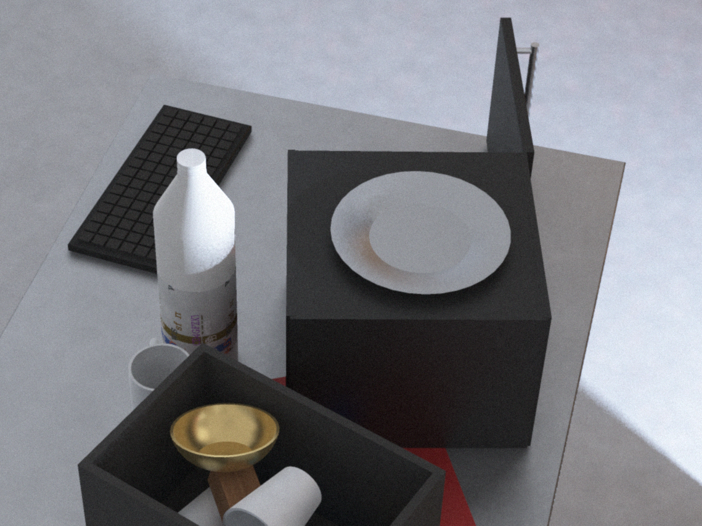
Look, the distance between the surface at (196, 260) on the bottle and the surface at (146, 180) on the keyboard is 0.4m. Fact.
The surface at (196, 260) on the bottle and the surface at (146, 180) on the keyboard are 0.4m apart.
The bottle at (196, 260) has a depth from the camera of 1.75m.
